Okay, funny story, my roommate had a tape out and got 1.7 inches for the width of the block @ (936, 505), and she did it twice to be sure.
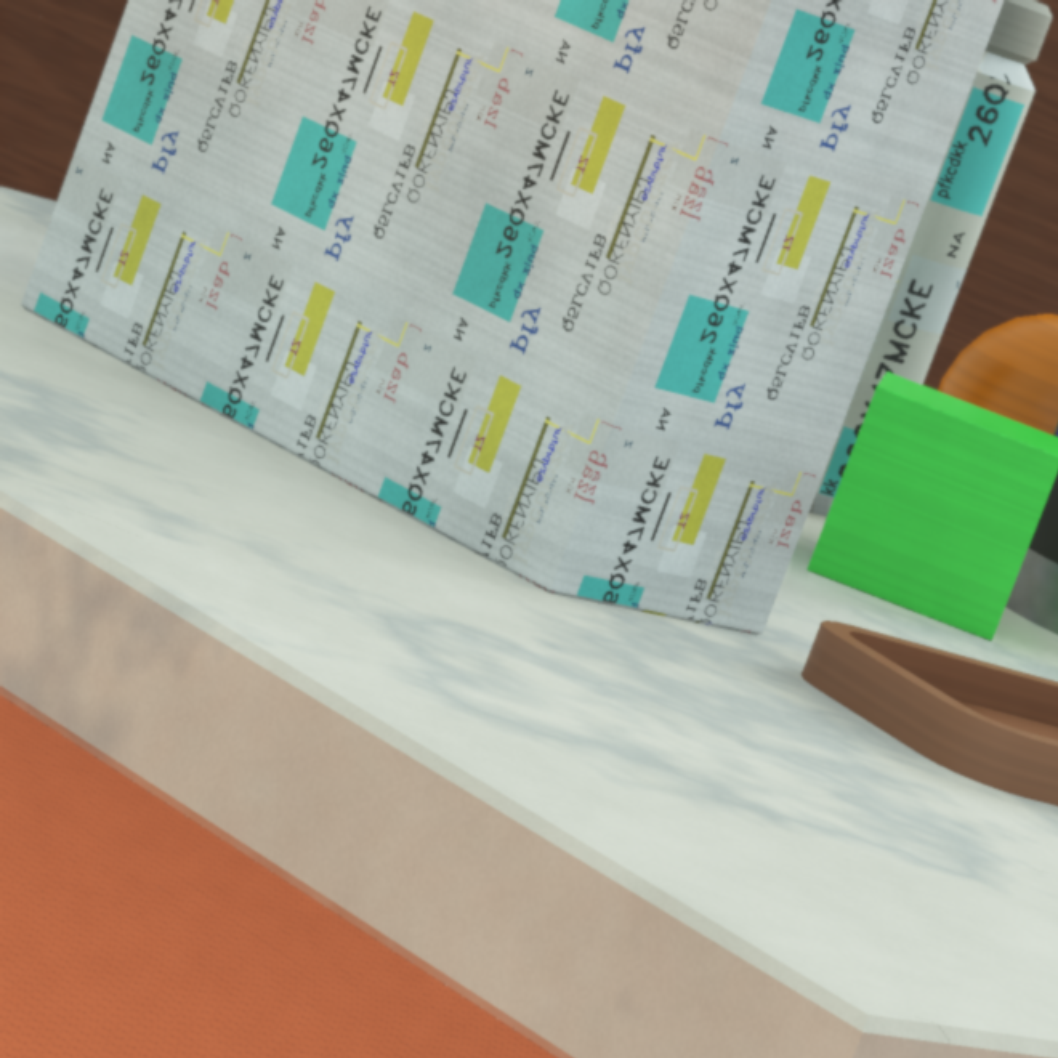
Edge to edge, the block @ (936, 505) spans 1.7 inches.
